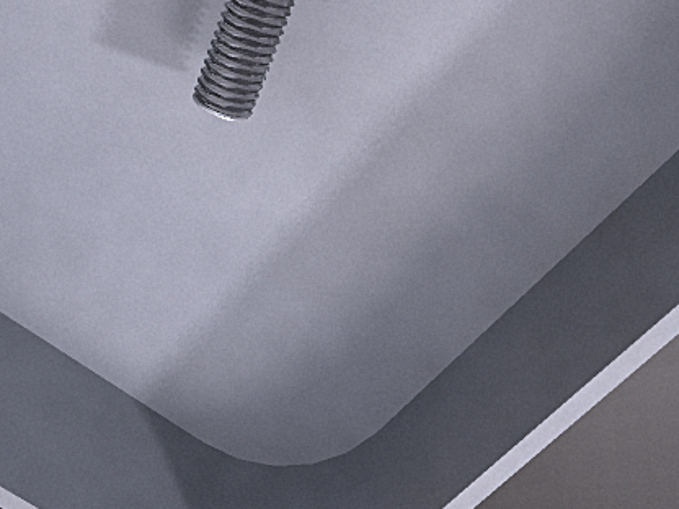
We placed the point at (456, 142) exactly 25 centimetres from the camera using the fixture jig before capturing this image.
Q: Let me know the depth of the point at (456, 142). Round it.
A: The camera is separated from the point at (456, 142) by 25 centimetres.
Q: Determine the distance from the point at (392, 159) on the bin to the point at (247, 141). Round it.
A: Going straight from the point at (392, 159) on the bin to the point at (247, 141) covers 4 centimetres.
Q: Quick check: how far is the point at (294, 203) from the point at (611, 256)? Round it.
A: A straight line from the point at (294, 203) to the point at (611, 256) would be 9 centimetres long.
